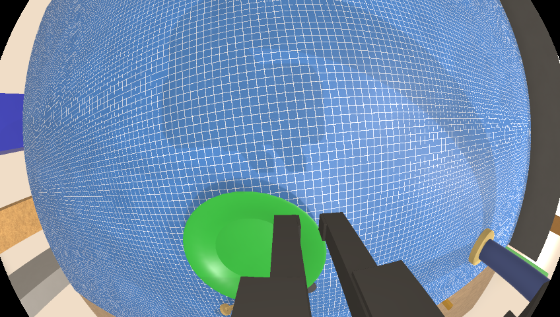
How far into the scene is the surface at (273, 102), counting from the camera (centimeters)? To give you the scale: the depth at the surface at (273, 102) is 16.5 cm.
16.5cm
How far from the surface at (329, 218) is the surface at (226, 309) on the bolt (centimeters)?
22.3cm
